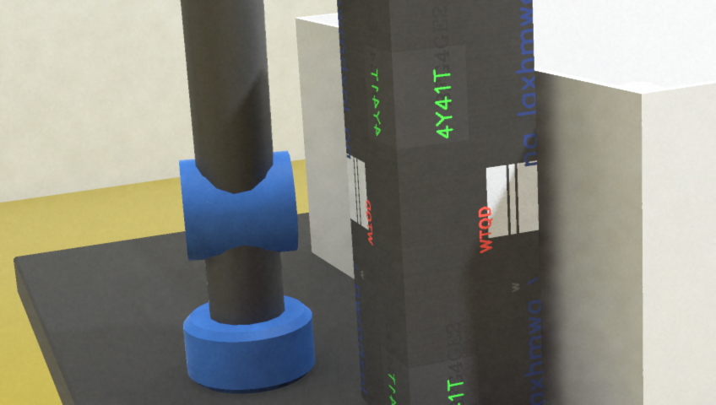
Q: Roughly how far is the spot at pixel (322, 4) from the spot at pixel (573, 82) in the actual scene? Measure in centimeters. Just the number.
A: 379.3
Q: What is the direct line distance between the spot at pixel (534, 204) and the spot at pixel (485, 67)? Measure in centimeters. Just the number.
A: 7.2
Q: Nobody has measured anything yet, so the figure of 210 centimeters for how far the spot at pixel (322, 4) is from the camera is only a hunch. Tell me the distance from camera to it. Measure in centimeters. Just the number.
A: 433.8
